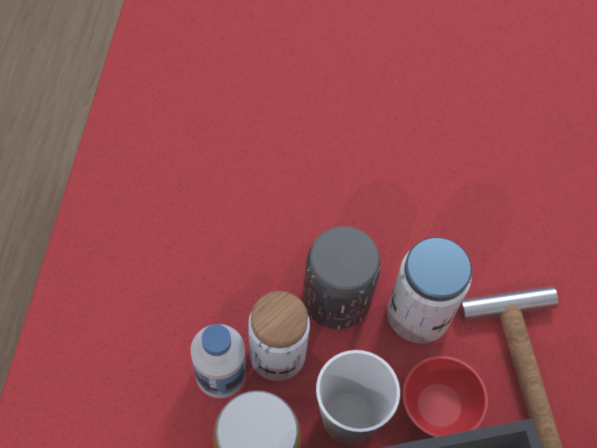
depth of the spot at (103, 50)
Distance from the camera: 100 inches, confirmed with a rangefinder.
100 inches.
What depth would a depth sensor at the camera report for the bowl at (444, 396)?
47.4 inches.
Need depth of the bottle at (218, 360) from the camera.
43.2 inches.
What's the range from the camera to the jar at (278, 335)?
42.7 inches.
